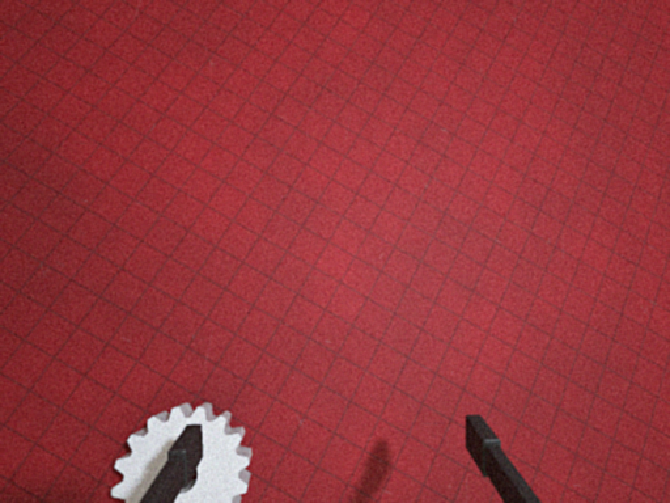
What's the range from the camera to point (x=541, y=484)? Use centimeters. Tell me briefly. 22.1 centimeters or so.
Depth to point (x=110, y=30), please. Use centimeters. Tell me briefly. Its depth is about 25.8 centimeters.
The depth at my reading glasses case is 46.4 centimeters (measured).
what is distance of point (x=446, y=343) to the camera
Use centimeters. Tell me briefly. 23.4 centimeters, roughly.
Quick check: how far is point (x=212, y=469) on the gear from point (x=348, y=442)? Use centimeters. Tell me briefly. It comes to 7 centimeters.
